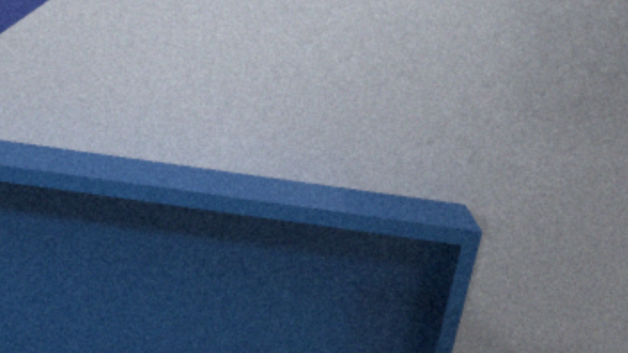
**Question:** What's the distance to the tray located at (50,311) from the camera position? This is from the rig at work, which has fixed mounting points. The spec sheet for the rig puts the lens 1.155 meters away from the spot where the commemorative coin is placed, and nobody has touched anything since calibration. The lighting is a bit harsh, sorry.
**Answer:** about 0.316 meters

